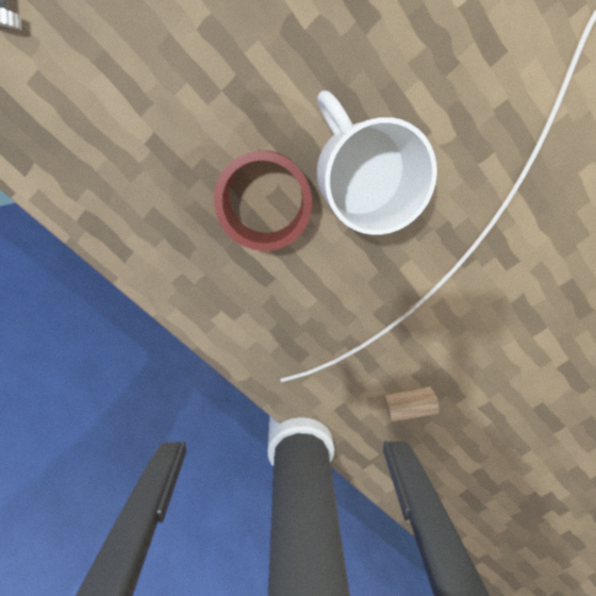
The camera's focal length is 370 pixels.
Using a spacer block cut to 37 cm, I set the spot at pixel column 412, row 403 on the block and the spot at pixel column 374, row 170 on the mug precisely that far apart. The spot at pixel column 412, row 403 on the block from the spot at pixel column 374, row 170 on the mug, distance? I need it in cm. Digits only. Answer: 37
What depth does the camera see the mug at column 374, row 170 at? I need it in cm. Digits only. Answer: 49.2
